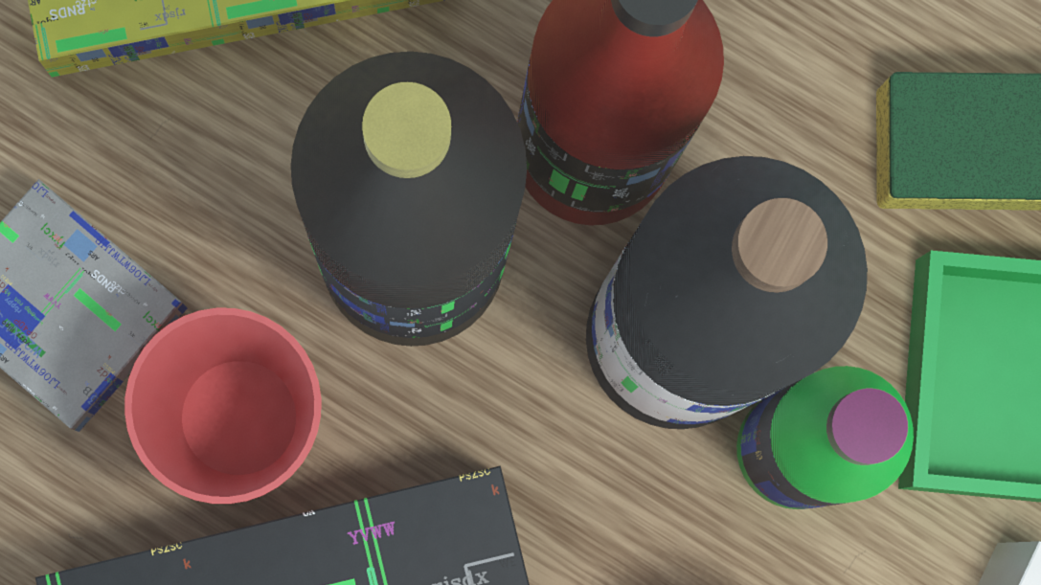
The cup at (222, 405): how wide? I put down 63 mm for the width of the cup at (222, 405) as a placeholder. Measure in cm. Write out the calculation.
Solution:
Depth ≈ 96.9 cm
Edge pixels: (124, 405), (320, 405)
Size in pixels = 320 - 124 = 196 px
Focal length ≈ 2220 px
Real size = depth * size in pixels / focal length = 96.9 * 196 / 2220 = 8.6 cm
